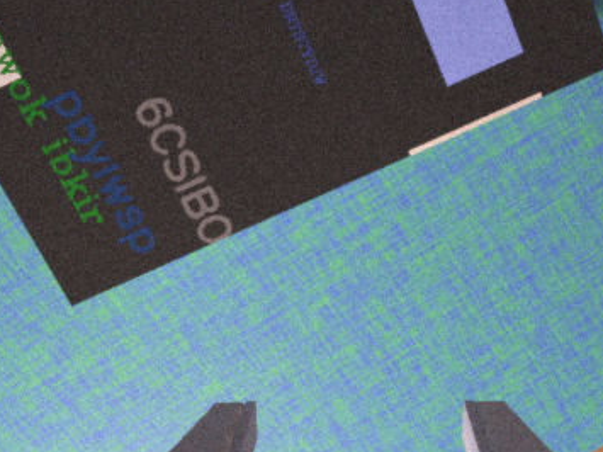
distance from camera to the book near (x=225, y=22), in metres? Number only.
0.226
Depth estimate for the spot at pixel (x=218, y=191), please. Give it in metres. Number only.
0.238
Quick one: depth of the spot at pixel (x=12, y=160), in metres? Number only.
0.24
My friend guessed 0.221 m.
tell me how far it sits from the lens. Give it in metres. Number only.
0.24
